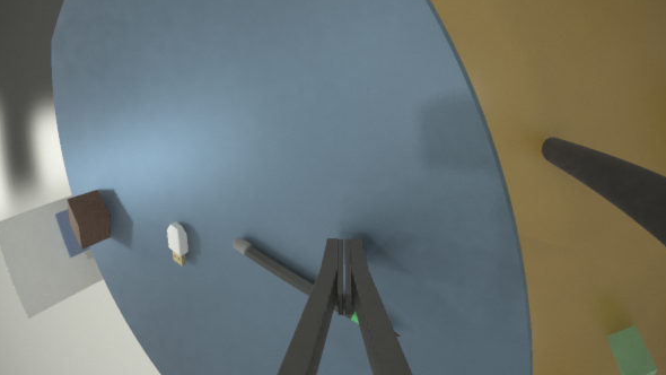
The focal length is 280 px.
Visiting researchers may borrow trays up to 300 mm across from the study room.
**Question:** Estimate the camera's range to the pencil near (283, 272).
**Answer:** 145 mm

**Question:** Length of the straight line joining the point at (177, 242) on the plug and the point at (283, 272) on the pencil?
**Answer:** 95 mm

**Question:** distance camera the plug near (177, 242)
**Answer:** 182 mm

